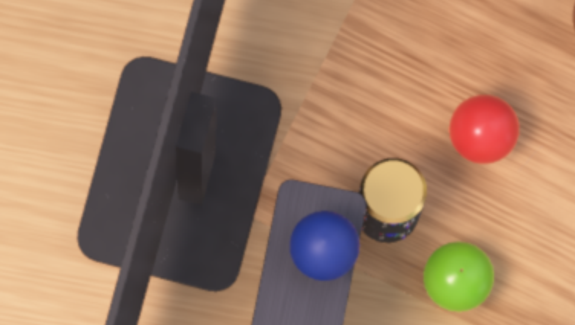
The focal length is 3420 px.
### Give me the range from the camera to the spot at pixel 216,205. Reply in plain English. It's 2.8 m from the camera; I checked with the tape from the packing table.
The depth is 2.8 m.

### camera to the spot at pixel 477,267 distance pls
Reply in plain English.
The depth is 2.75 m.

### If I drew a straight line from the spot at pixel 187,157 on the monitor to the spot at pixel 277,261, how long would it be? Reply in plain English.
Straight line: 0.11 m.

